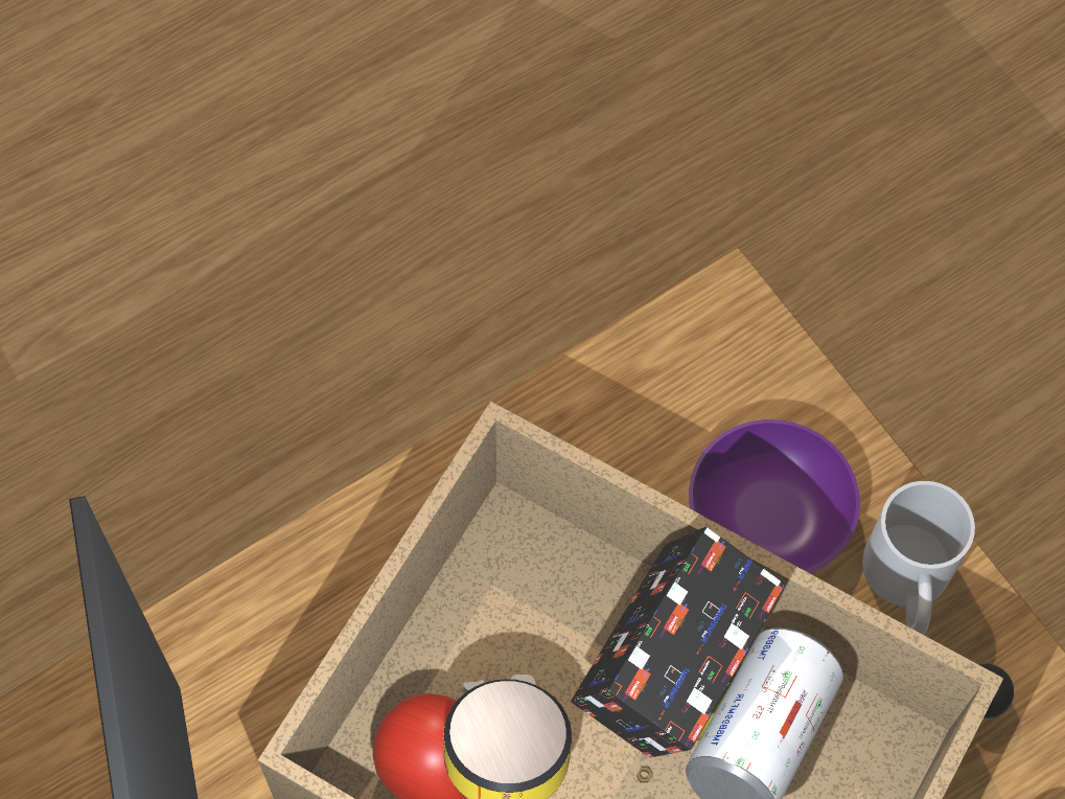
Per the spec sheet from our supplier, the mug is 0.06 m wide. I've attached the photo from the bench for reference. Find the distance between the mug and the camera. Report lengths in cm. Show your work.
True size = 6.0 cm (given)
Opposite edges: (873, 528), (955, 571)
Apparent size = √((955 - 873)² + (571 - 528)²) = 93 px
Focal length ≈ 2100 px
Distance = focal length · true size / apparent size = 2100 · 6.0 / 93 = 135.5 cm
